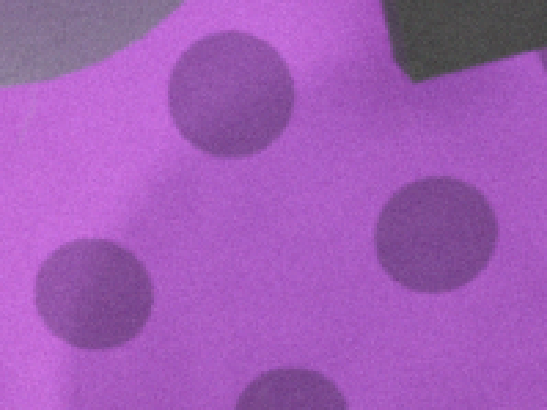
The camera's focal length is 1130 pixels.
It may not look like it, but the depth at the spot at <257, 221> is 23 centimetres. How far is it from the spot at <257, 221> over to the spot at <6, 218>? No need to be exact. I get 5 centimetres.
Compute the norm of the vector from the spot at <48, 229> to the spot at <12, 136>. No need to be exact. 2 centimetres
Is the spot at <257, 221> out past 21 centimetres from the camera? yes
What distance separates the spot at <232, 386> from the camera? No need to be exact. That's 24 centimetres.
